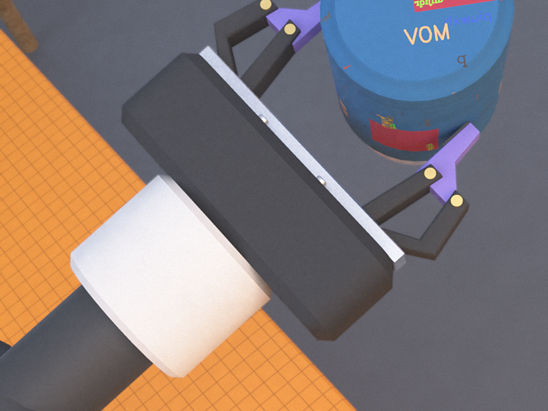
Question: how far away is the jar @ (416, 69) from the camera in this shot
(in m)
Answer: 0.451 m

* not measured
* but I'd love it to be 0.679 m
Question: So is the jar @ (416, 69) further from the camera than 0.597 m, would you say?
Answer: Nope

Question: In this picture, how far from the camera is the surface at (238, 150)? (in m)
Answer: 0.486 m

